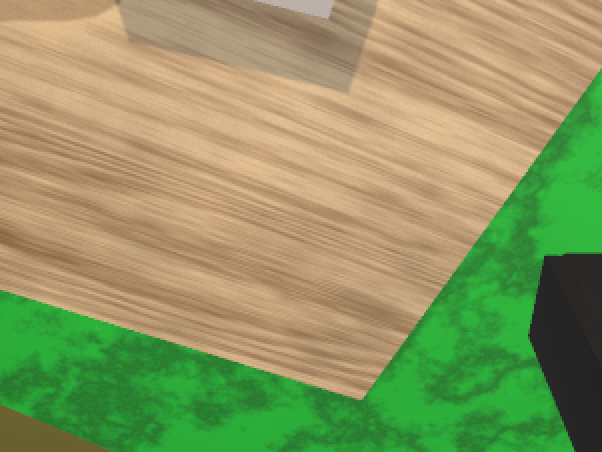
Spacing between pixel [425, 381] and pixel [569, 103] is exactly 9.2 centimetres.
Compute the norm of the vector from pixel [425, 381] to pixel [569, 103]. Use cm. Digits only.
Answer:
9.2
